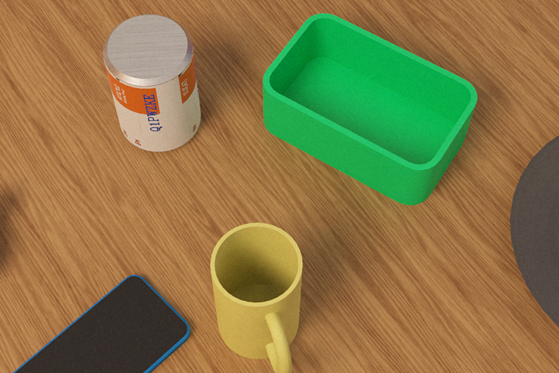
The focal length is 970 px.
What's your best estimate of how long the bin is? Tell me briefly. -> around 17.8 cm
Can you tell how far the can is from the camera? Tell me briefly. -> 77.7 cm, roughly.
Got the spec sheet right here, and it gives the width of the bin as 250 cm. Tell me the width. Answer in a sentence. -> It looks closer to 12 cm, so I'd double-check that 250 cm.
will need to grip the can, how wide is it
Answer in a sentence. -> It's about 7.1 cm across.
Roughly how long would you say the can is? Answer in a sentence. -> I make the can about 12.5 cm.
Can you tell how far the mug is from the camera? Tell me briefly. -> Around 79.3 cm.
